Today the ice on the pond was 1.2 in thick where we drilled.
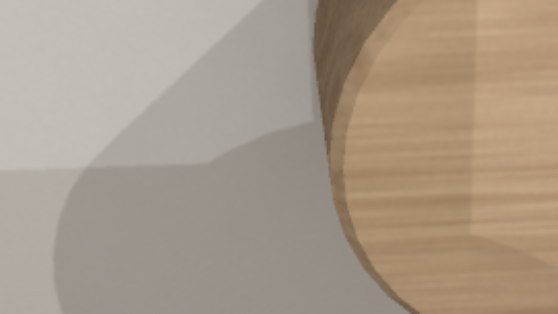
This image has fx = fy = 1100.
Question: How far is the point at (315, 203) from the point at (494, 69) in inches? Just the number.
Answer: 1.7

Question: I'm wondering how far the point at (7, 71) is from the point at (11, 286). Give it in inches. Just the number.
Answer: 1.1

